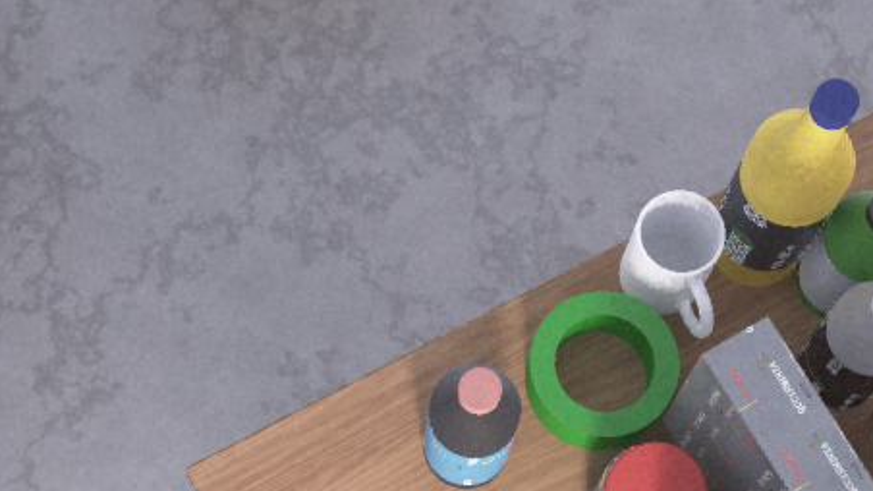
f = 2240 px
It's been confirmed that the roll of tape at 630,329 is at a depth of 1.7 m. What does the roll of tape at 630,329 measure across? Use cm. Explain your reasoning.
Depth ≈ 170.0 cm (from the question)
Edges: (531, 347), (672, 394)
Span in the image = √((672 − 531)² + (394 − 347)²) = 149 px
Actual span = depth × span in the image / focal length = 170.0 × 149 / 2240 = 11.3 cm
